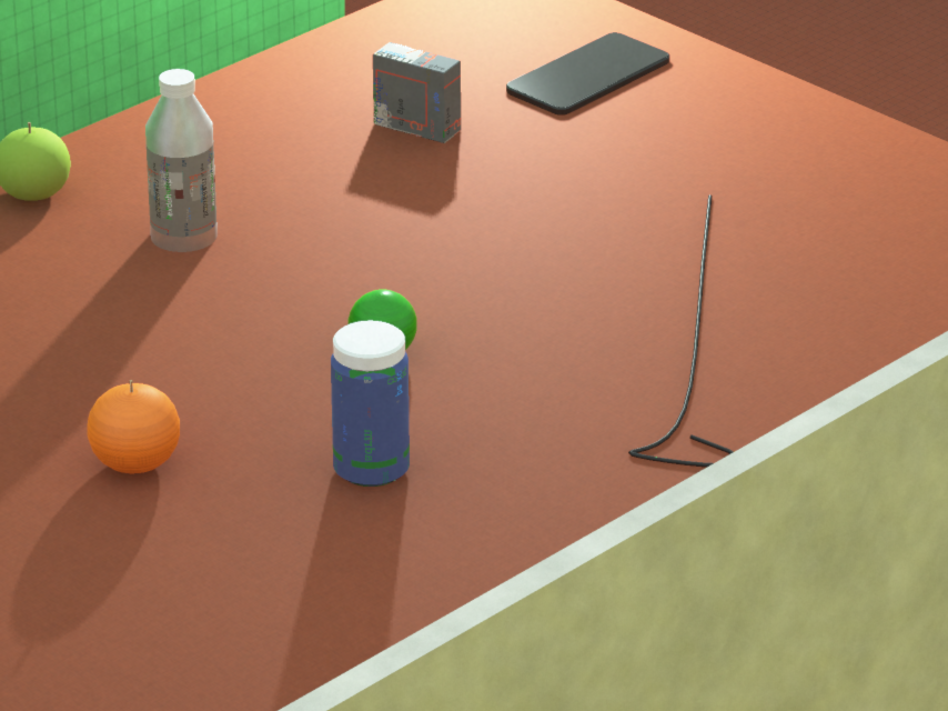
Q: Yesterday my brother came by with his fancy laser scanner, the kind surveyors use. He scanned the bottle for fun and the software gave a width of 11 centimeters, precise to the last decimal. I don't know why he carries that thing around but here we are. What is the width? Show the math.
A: Real span = 11.0 cm (given)
No estimate is needed, so the answer is 11.0 cm.
